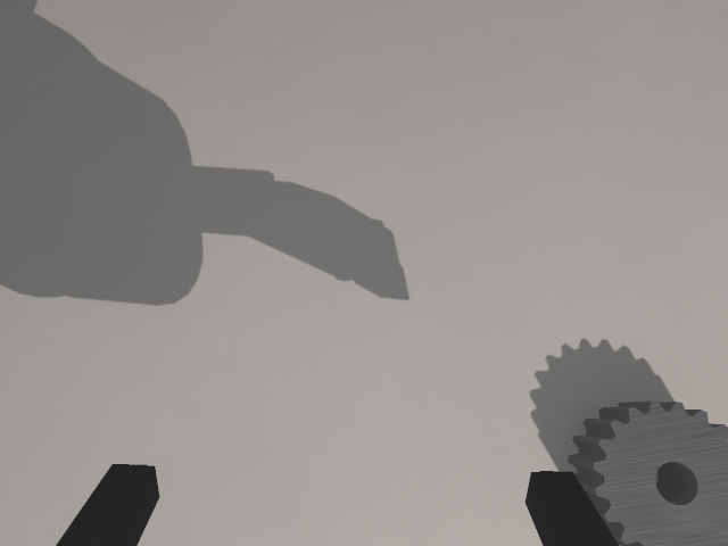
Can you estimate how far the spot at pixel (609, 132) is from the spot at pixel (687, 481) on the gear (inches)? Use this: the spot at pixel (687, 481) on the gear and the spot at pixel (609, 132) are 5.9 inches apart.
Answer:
5.9
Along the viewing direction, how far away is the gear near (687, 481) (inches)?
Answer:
6.7
